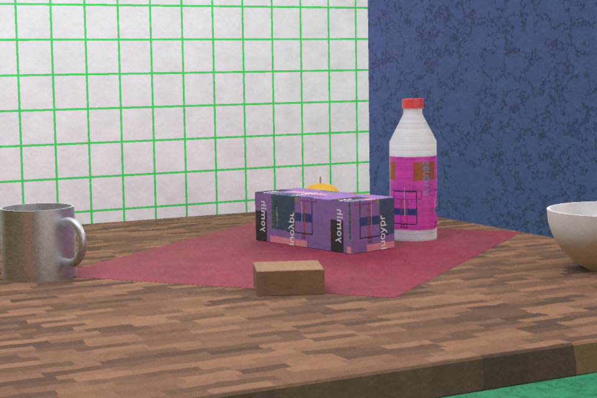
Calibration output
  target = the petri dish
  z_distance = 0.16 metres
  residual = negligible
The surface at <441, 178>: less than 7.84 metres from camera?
Yes.

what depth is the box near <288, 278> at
Around 1.28 metres.

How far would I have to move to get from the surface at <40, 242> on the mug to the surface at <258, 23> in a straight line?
Around 0.77 metres.

